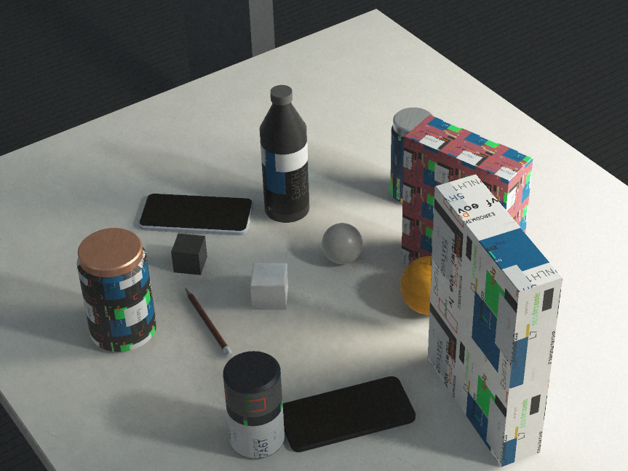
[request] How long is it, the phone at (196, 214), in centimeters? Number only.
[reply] 16
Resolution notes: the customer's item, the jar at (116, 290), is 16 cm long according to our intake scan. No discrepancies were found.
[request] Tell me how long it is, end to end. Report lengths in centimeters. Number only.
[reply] 16
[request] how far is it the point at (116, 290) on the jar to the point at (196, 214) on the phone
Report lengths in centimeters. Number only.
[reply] 29
